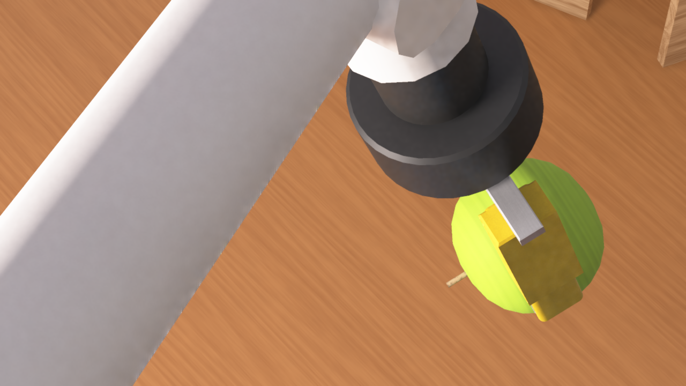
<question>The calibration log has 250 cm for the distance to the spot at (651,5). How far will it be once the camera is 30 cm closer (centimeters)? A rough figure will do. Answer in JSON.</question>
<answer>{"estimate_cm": 220}</answer>
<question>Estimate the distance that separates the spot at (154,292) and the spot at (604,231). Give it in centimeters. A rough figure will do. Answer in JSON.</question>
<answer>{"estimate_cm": 179}</answer>
